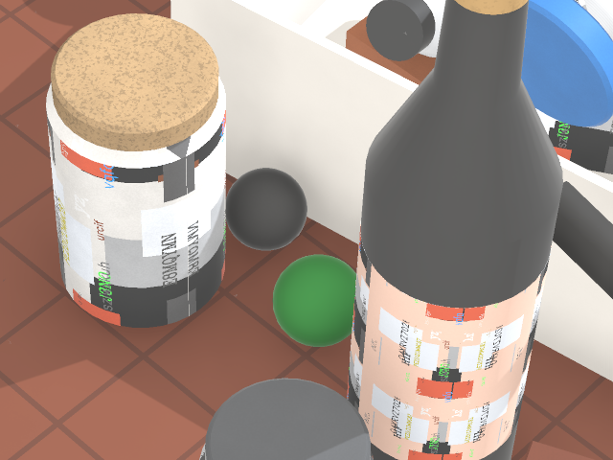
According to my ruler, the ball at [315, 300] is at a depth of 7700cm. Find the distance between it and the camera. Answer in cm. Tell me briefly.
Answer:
That 7700cm doesn't fit this picture. I'd estimate 95.4cm.
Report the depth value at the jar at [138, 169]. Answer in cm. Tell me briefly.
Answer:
About 89.6cm.
